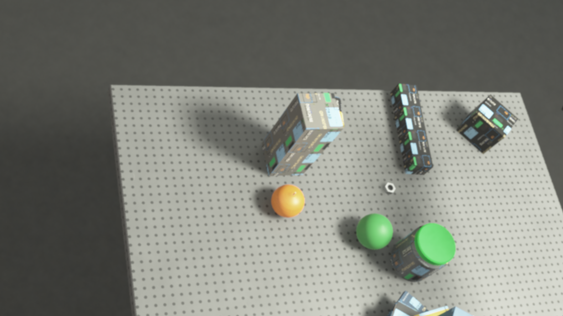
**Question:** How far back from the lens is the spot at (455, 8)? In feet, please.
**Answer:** Depth: 10.5 feet.

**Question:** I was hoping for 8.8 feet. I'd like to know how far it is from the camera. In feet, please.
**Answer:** I'd estimate 10.5 feet.

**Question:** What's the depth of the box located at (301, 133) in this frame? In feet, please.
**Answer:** Close to 4.3 feet.

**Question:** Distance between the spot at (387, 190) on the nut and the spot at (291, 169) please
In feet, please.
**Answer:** Looks like 0.7 feet.

